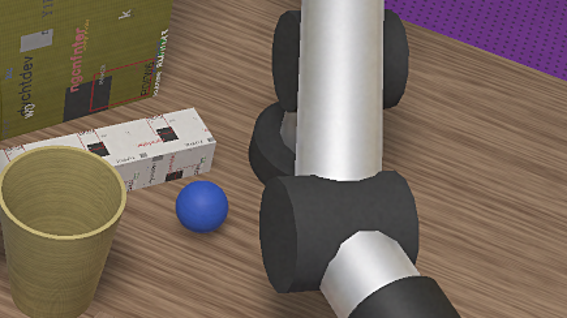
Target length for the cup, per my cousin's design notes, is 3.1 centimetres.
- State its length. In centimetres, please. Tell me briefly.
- About 12.7 centimetres, I think.
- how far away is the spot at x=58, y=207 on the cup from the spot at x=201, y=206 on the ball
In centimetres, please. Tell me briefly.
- roughly 11.7 centimetres
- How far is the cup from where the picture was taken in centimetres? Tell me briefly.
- Looks like 89 centimetres.
